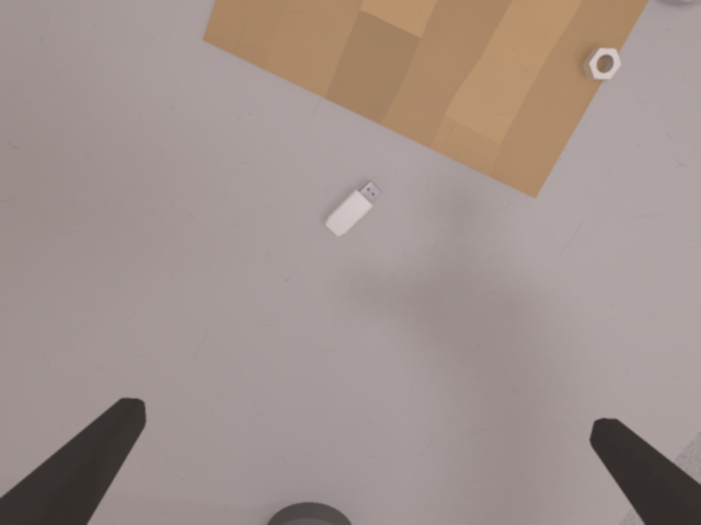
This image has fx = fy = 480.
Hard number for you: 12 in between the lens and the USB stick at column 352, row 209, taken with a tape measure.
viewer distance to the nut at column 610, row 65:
11 in
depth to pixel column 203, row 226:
12 in
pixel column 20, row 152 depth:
12 in
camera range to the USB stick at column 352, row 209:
12 in
